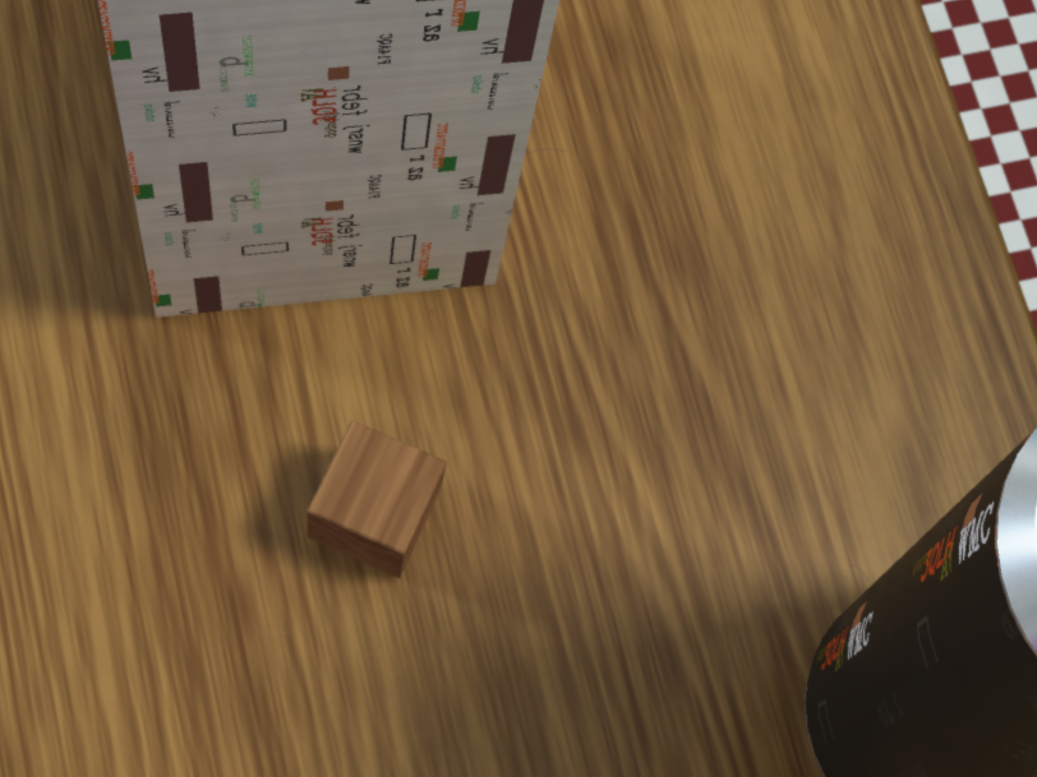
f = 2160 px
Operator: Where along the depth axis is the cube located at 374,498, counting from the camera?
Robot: 0.411 m
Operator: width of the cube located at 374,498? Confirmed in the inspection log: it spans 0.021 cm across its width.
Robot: That 0.021 cm doesn't fit this picture. I'd estimate 0.021 m.
